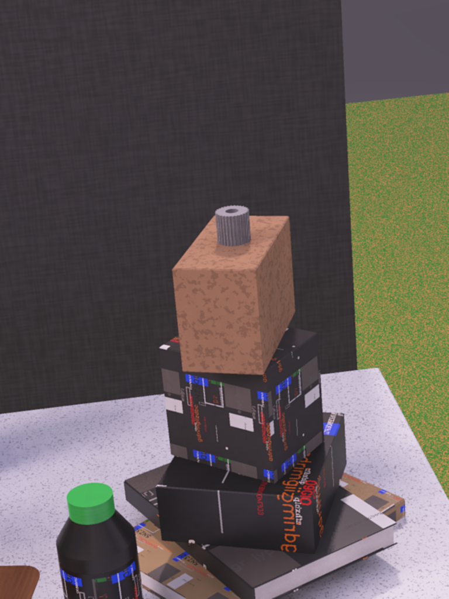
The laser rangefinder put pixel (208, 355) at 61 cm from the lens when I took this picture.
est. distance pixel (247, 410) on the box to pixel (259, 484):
4 cm
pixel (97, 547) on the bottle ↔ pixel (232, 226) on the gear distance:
16.5 cm
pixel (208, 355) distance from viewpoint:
61 cm
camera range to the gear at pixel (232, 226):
61.3 cm
